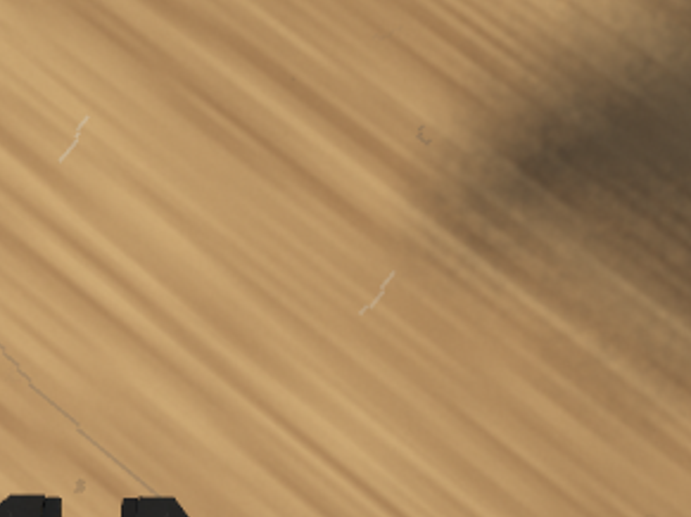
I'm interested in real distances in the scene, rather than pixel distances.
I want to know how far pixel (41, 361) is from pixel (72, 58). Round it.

6 cm

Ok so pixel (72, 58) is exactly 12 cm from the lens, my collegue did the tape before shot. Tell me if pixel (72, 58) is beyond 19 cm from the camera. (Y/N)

N

